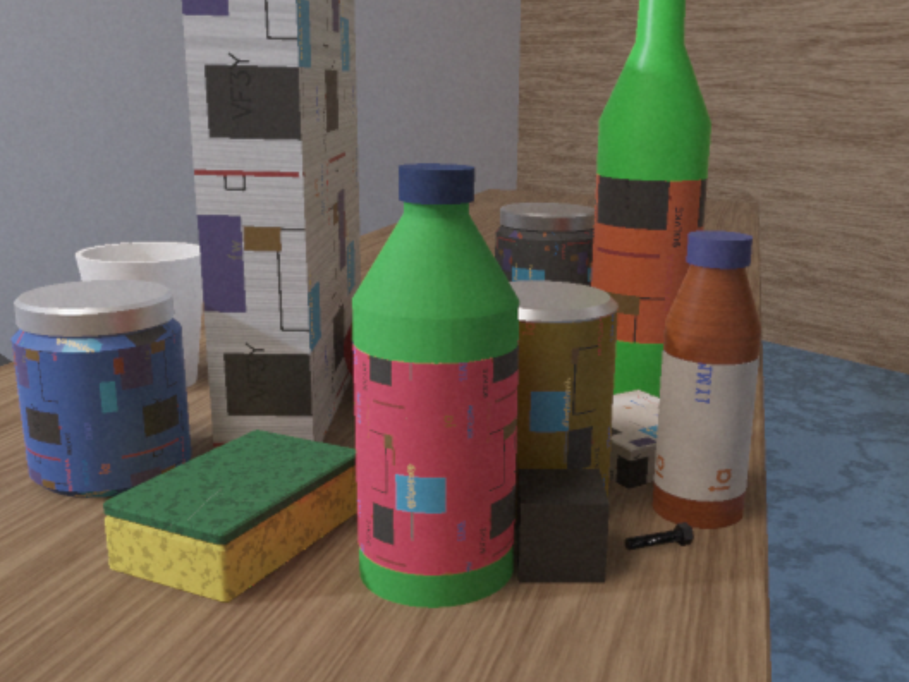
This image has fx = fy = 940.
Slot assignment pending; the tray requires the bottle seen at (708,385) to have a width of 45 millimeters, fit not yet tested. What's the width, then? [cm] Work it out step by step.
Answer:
Distance ≈ 44.8 cm
Opposite edges: (662, 375), (754, 383)
Apparent size = √((754 − 662)² + (383 − 375)²) = 92 px
Actual size = distance × apparent size ÷ focal length = 44.8 × 92 ÷ 940 = 4.4 cm
